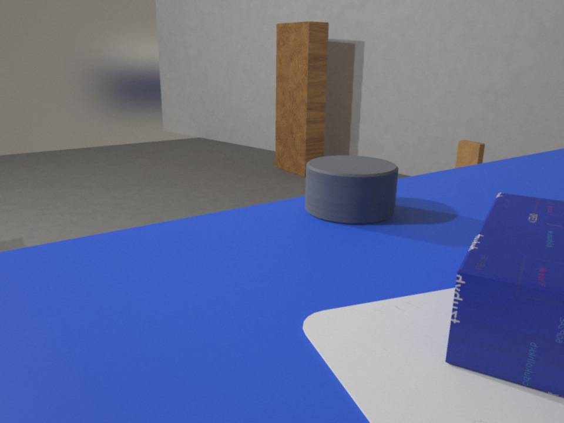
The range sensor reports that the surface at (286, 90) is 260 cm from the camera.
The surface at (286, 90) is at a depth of 260 cm.
